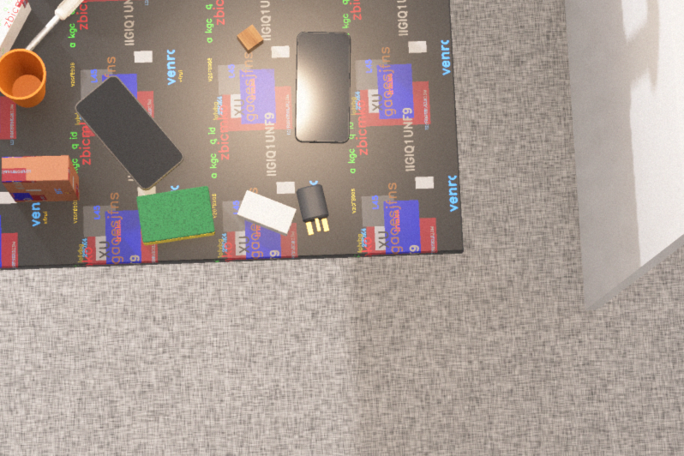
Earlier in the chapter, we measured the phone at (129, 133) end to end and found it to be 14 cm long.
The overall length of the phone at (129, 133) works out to 14 cm.
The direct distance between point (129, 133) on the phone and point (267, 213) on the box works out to 20 cm.
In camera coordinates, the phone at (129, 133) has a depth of 293 cm.
